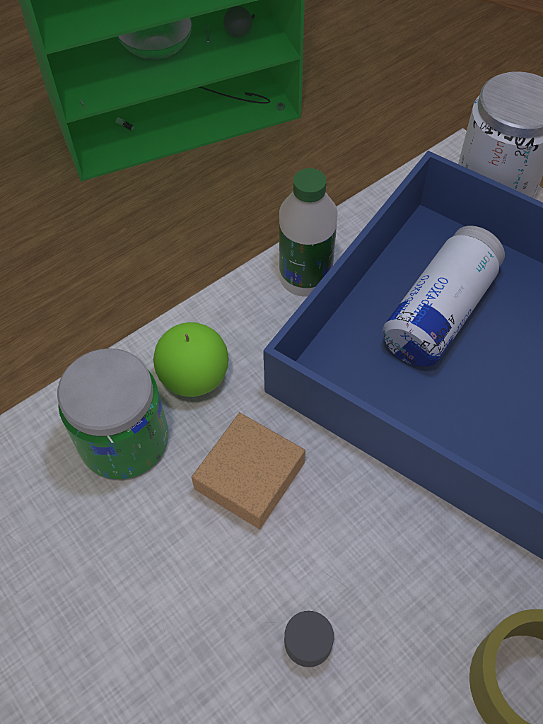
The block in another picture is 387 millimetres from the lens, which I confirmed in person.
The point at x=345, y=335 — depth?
about 789 millimetres
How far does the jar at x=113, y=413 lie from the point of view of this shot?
about 635 millimetres
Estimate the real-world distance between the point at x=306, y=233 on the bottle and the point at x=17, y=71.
about 1630 millimetres
